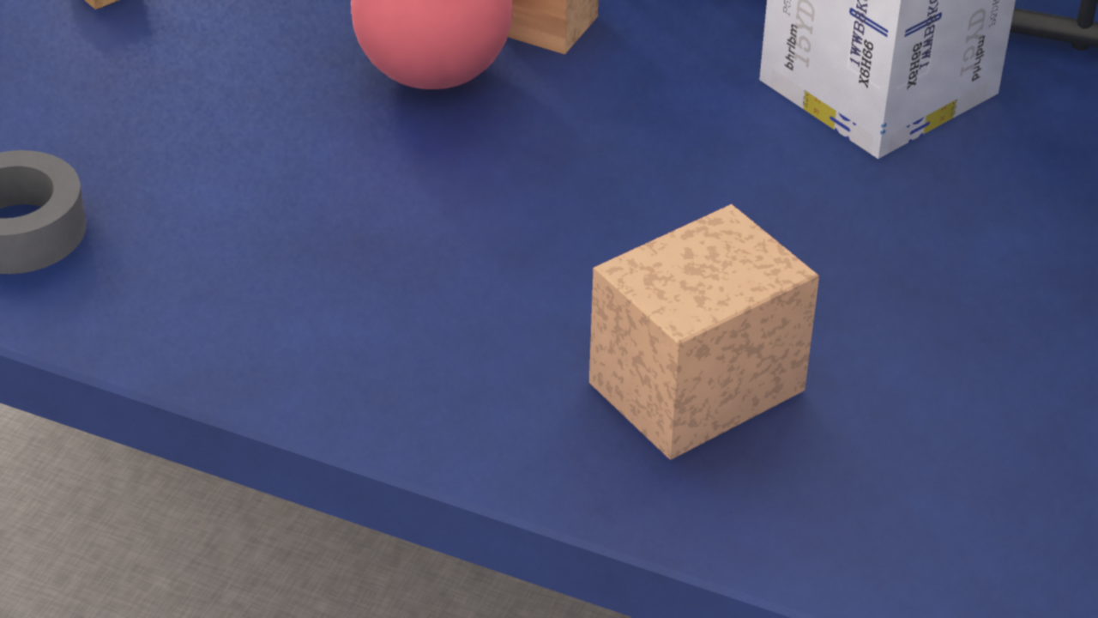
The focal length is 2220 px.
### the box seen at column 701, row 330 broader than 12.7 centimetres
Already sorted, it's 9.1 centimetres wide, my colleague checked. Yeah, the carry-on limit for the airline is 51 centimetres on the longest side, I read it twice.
no

